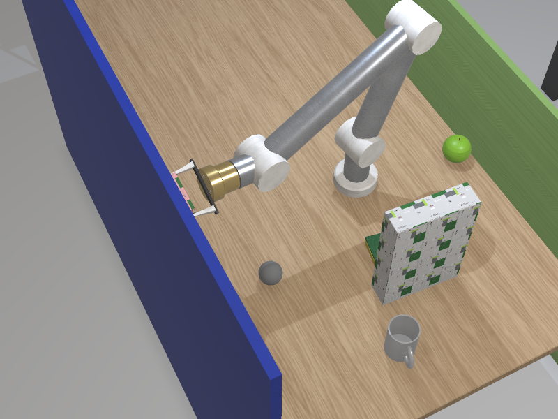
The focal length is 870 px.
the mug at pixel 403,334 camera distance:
6.4 ft
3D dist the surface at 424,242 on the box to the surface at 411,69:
3.5 ft
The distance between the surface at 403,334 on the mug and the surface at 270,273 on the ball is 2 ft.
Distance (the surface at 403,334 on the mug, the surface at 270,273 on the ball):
2 ft
